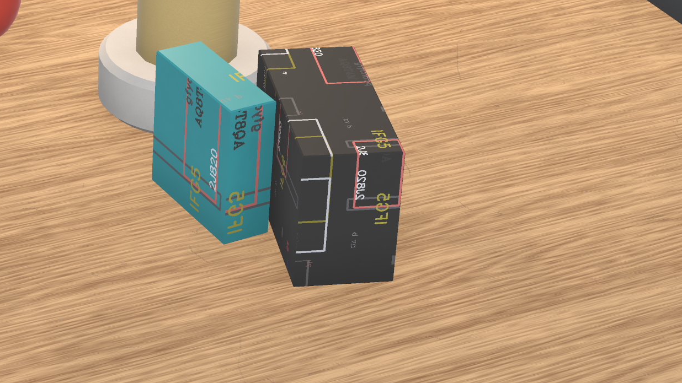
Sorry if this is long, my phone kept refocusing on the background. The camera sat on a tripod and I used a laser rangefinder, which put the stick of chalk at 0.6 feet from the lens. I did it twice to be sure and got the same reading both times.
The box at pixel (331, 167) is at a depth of 4.2 feet.
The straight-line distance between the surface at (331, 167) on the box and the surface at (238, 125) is 0.2 feet.
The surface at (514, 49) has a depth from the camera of 5.2 feet.
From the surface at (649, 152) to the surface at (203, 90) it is 1 foot.
